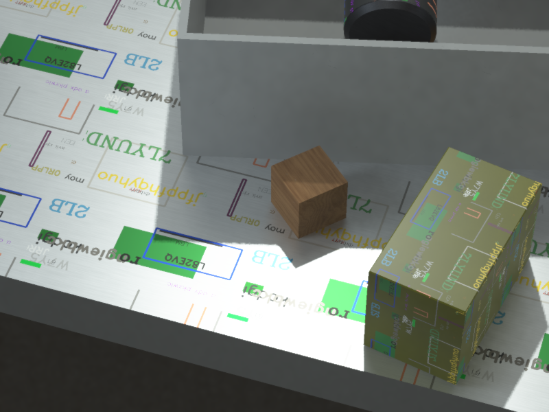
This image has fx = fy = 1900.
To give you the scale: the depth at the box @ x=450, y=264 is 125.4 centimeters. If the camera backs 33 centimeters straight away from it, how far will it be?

158.4 centimeters

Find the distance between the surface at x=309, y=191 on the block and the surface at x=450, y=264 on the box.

14.2 centimeters

